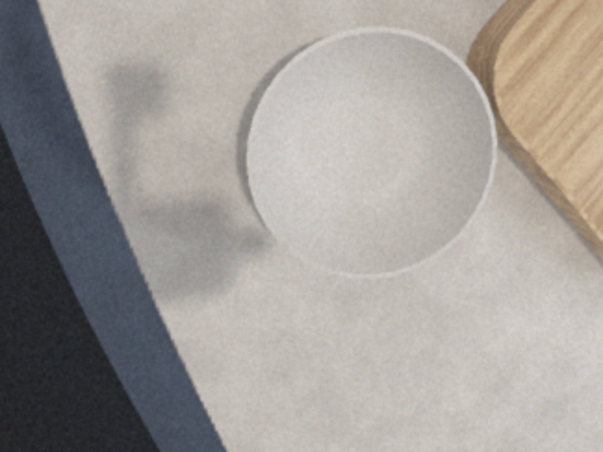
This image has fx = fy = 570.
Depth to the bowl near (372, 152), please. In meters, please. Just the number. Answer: 0.36
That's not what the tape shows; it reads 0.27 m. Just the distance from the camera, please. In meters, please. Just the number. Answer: 0.27
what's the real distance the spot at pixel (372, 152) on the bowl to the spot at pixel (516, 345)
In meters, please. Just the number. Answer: 0.156
